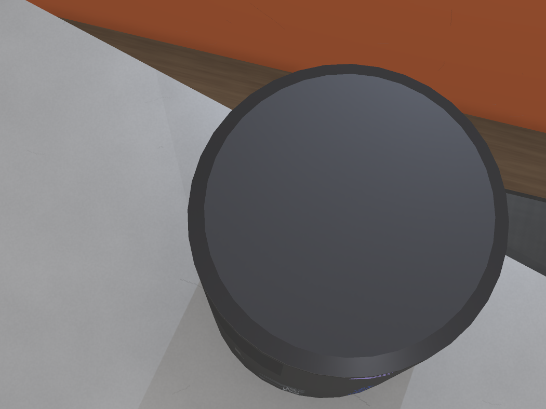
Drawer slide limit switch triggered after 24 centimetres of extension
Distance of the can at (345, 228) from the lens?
23.6 centimetres
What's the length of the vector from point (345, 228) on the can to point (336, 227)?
0.2 centimetres
